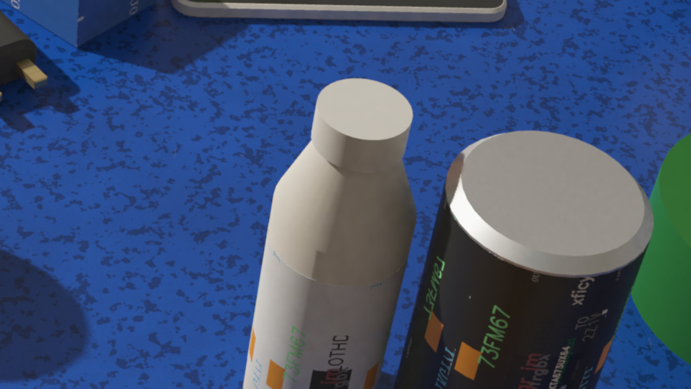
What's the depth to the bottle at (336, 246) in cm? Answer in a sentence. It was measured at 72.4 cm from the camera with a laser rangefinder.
The camera sees the bottle at (336, 246) at a depth of 72.4 cm.

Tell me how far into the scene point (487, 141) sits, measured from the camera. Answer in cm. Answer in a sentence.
Point (487, 141) has a depth from the camera of 73.4 cm.

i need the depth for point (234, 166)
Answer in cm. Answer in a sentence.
Point (234, 166) has a depth from the camera of 95.8 cm.

